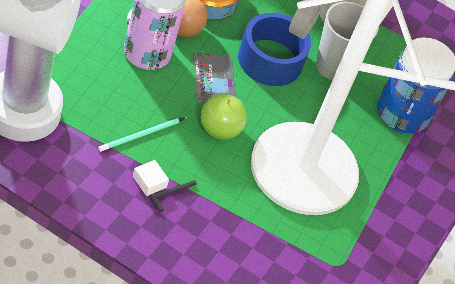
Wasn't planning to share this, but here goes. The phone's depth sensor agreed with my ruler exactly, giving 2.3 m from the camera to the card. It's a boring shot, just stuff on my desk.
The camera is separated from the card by 2.3 m.
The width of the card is 0.07 m.
